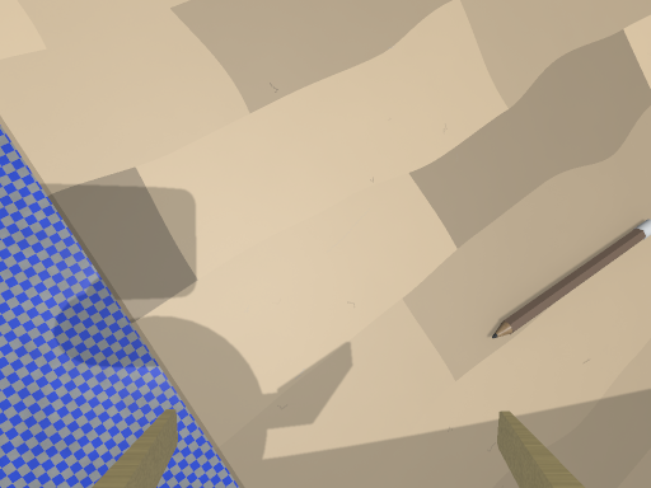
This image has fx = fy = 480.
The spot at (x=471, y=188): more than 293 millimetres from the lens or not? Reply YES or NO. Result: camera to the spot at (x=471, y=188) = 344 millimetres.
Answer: YES
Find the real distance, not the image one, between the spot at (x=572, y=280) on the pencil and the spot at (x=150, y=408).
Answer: 1283 millimetres
